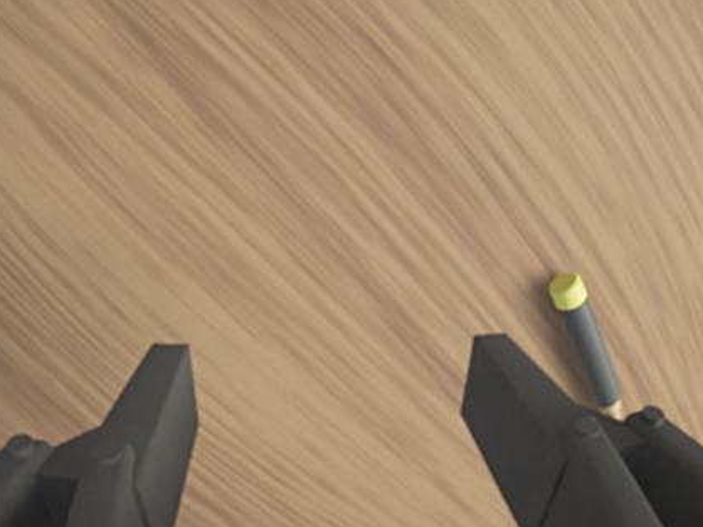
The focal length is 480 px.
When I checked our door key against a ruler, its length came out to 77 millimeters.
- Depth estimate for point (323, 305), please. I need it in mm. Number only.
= 208
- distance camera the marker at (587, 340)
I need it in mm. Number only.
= 211
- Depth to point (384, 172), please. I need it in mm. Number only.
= 193
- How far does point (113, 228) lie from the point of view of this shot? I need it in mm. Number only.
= 187
